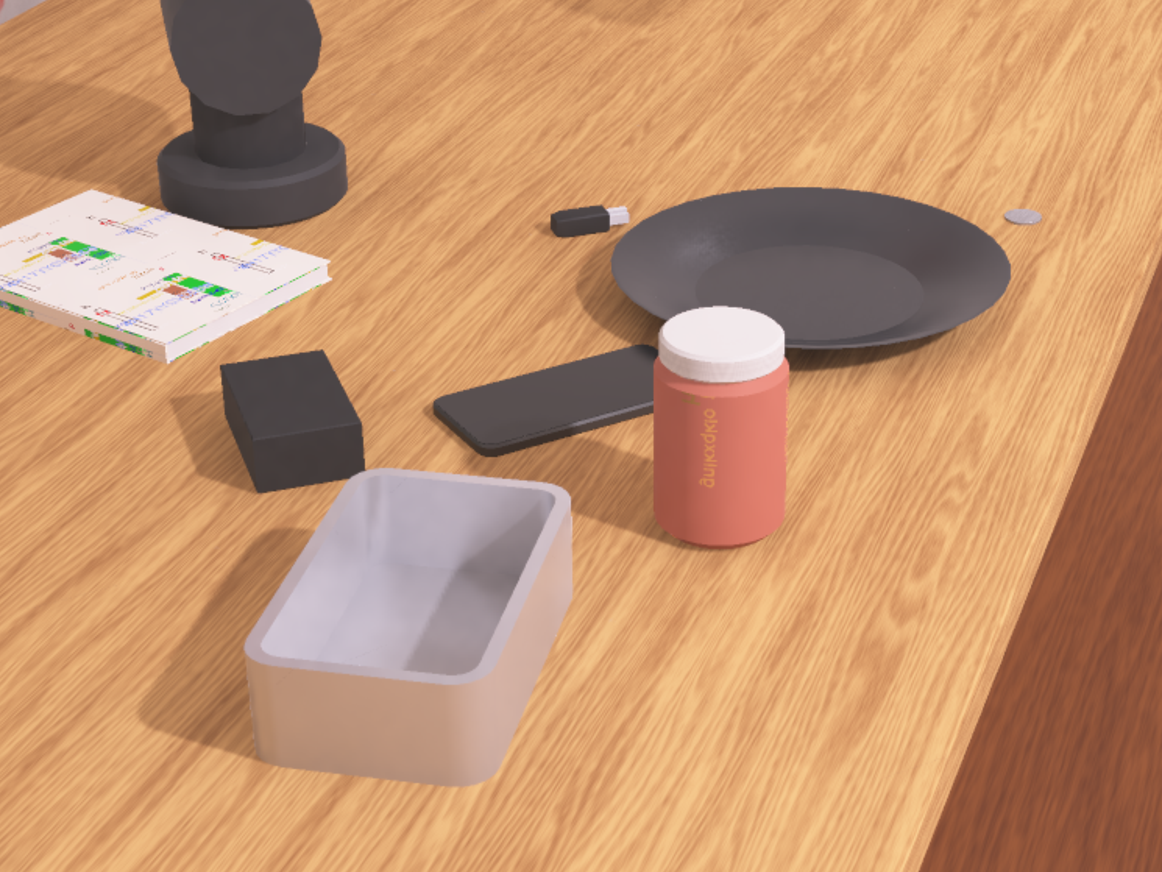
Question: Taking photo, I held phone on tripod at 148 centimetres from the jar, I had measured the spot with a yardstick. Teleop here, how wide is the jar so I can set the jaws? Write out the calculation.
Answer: Depth ≈ 148.0 cm (your figure)
Edges: (654, 428), (786, 428)
Size in pixels = 786 - 654 = 132 px
Focal length ≈ 2340 px
True size = depth * size in pixels / focal length = 148.0 * 132 / 2340 = 8.3 cm
